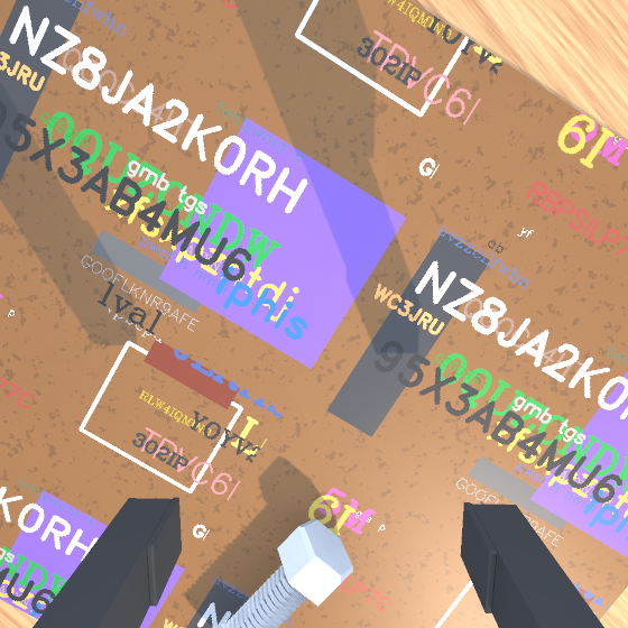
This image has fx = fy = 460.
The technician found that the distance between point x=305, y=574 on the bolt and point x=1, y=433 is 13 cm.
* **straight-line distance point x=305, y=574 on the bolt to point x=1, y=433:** 13 cm.
